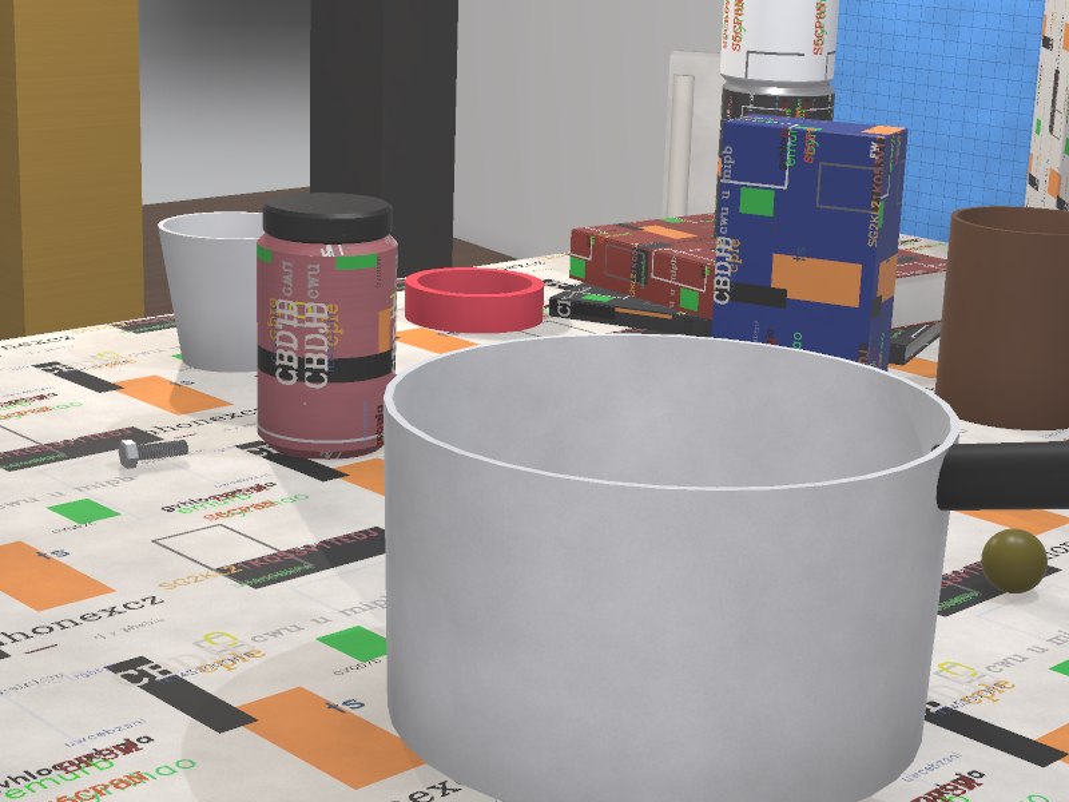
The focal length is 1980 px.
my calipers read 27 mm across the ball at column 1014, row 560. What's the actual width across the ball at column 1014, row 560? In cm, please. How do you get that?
True size = 2.7 cm (given)
No estimate is needed, so the answer is 2.7 cm.
